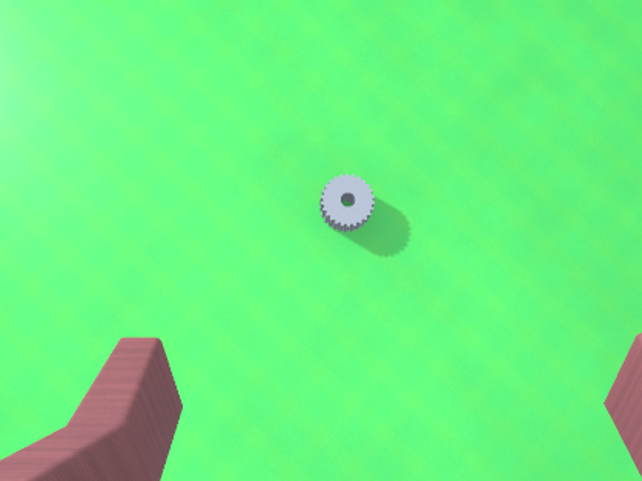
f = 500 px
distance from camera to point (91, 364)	17.8 centimeters.
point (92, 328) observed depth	18 centimeters.
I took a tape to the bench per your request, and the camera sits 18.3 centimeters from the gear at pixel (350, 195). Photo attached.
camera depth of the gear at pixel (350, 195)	18.3 centimeters.
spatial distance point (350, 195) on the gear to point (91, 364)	10.9 centimeters.
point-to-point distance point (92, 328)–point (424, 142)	14.1 centimeters.
